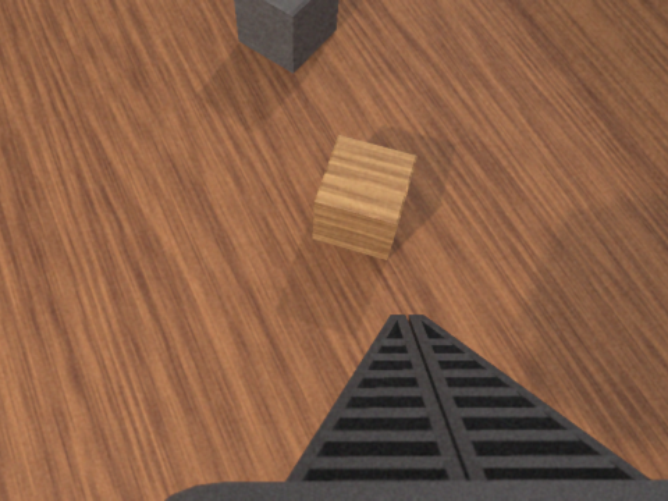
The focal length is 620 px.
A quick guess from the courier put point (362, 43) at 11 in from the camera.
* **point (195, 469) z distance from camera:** 9 in
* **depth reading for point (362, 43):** 13 in
